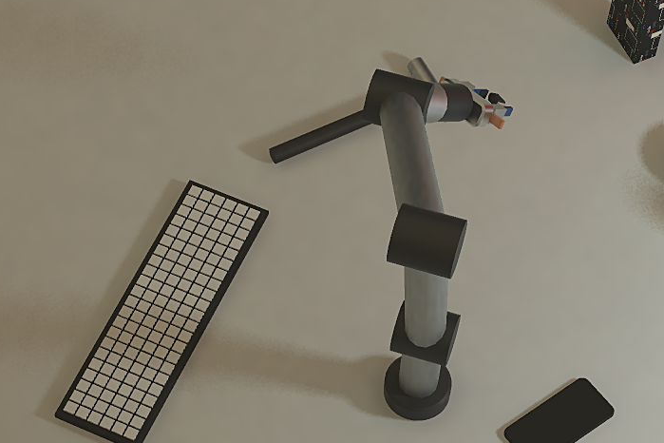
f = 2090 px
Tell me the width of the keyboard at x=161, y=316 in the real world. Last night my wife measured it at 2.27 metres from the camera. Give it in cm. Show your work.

Distance = 227.0 cm, as given
Endpoints: (125, 293), (200, 335)
Apparent size = sqrt((200 - 125)^2 + (335 - 293)^2) = 86 px
True size = distance * apparent size / focal length = 227.0 * 86 / 2090 = 9.3 cm
